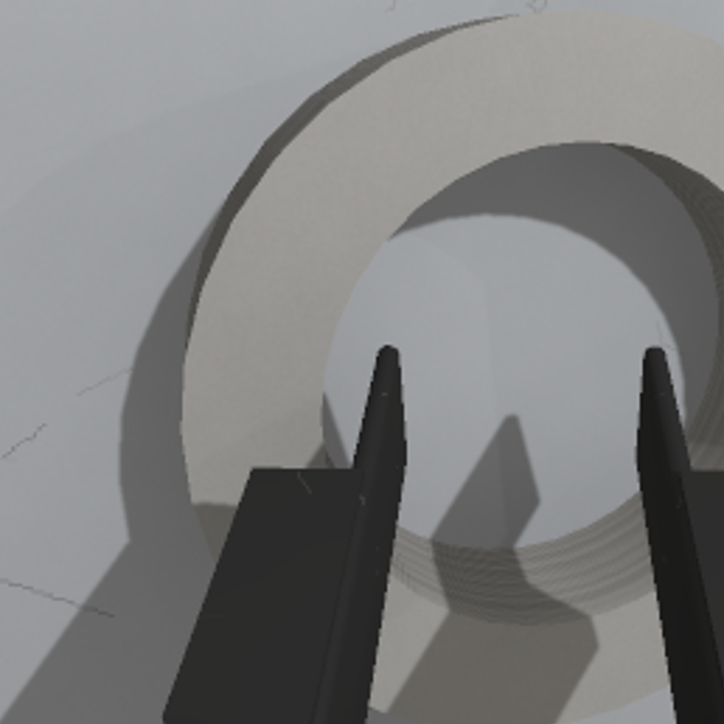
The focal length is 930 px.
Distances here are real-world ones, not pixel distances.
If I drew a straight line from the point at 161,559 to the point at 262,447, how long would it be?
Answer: Going straight from the point at 161,559 to the point at 262,447 covers 1.6 inches.
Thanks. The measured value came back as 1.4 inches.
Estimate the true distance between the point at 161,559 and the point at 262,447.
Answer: The Euclidean distance from the point at 161,559 to the point at 262,447 measures 1.4 inches.
